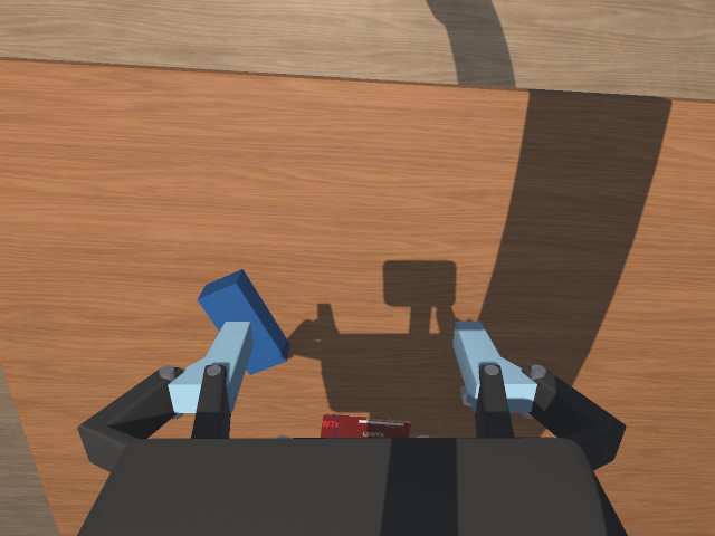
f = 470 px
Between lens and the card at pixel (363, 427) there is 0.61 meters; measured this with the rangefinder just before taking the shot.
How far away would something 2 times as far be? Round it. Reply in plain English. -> It works out to 1.22 meters.
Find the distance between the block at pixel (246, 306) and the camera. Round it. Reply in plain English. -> 0.49 meters.
